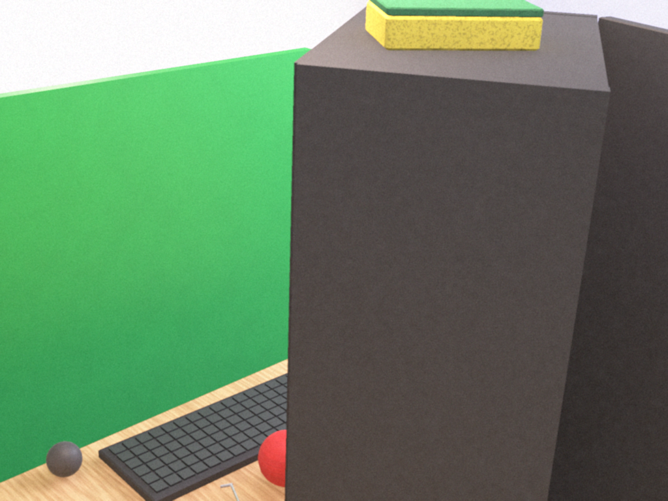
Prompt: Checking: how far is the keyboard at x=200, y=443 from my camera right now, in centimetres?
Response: 120.9 centimeters.

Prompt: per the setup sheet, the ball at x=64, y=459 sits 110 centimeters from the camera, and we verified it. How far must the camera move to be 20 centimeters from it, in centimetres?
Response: 90 centimeters.

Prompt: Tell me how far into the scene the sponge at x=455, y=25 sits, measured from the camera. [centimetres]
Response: 64.2 centimeters.

